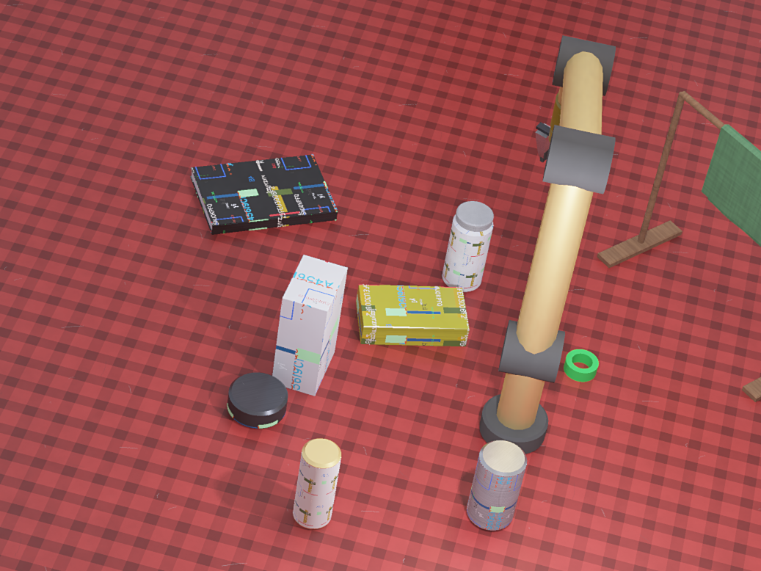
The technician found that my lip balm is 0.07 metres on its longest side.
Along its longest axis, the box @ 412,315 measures 0.17 metres.
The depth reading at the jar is 3.22 metres.
